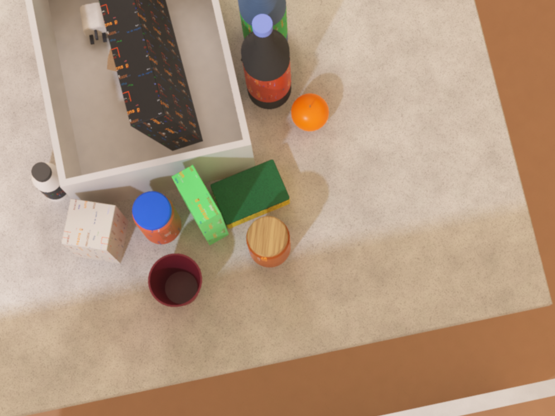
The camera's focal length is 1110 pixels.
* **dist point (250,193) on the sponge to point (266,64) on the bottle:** 24cm
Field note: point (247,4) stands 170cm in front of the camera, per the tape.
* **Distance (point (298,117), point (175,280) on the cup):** 33cm
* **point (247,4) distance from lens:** 170cm
